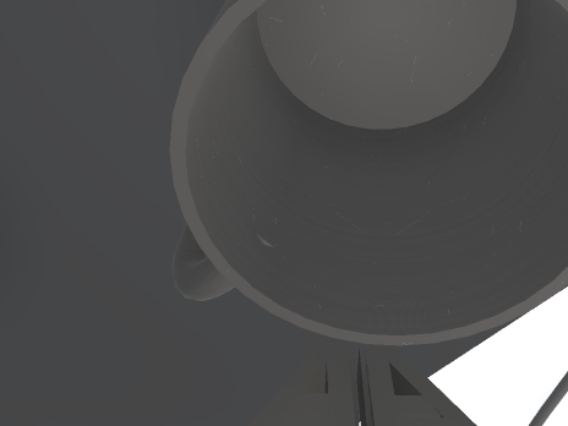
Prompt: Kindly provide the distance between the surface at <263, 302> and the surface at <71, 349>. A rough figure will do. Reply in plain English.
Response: Straight line: 0.2 m.

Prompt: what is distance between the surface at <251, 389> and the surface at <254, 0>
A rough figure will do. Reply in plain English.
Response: It comes to 0.24 m.

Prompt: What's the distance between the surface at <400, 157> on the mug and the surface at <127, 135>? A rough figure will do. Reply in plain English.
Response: About 0.1 m.

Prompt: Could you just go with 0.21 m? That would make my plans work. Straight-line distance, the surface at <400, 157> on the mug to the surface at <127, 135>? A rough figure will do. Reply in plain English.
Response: Around 0.1 m, point to point.

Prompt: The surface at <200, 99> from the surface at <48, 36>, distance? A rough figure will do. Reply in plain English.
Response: Estimated: 0.12 m.

